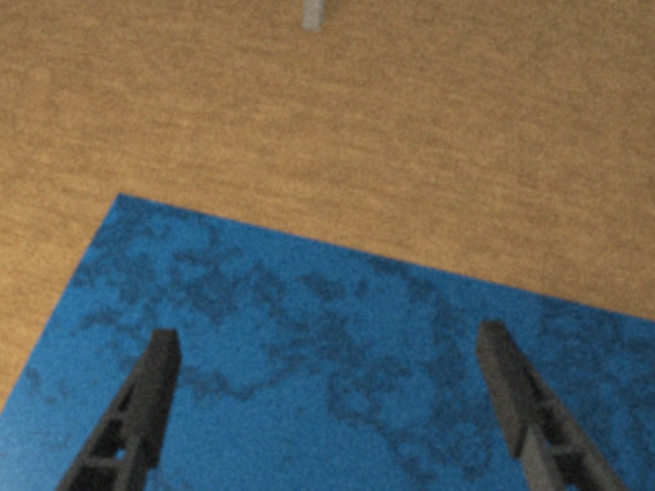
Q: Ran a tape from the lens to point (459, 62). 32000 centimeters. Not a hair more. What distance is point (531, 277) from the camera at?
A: 157.7 centimeters.
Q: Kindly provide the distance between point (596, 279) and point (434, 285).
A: 116.9 centimeters.
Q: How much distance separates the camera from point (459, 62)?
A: It looks closer to 206.8 centimeters, so I'd double-check that 32000 centimeters.
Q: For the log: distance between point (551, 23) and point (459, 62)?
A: 50.6 centimeters.
